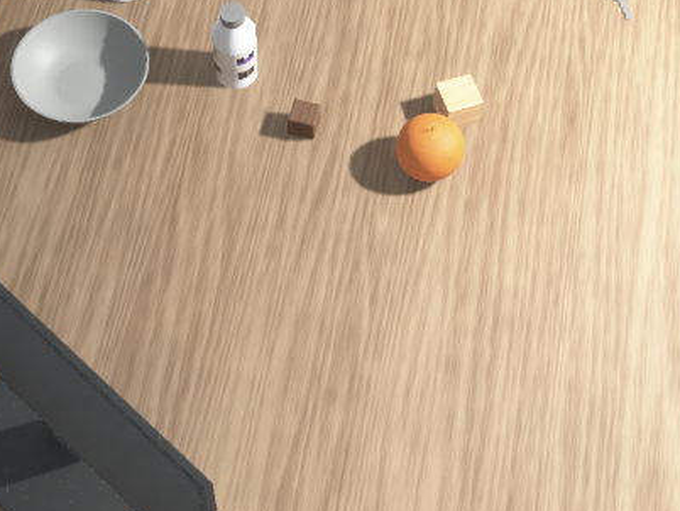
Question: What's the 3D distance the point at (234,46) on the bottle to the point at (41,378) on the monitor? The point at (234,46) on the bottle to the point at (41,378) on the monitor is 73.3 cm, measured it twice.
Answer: 73.3 cm

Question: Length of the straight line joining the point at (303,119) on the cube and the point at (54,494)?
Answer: About 67.6 cm

